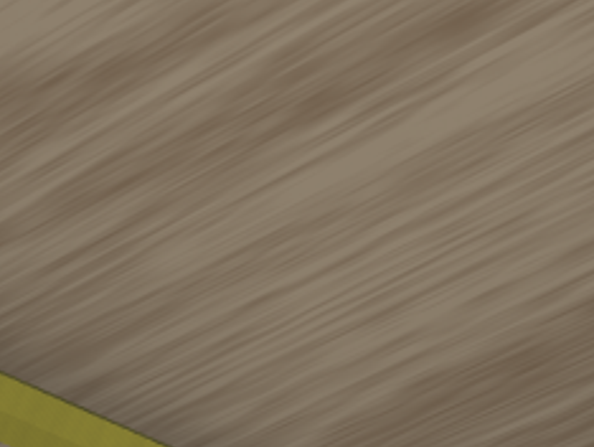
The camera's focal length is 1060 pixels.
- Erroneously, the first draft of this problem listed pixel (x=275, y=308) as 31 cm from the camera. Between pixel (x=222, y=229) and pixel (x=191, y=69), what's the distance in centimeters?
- 2.2 cm.
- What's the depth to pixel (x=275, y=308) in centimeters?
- 14.3 cm.
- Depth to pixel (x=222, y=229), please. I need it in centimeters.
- 13.9 cm.
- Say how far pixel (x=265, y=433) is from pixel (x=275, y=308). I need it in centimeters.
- 2 cm.
